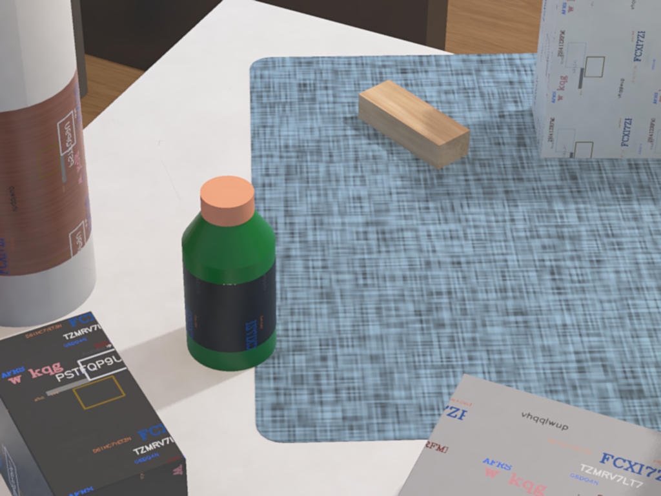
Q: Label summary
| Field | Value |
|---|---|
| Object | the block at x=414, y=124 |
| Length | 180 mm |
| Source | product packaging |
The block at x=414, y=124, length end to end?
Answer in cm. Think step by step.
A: Actual span = 18.0 cm (given)
There's nothing to calculate: the length is 18.0 cm.
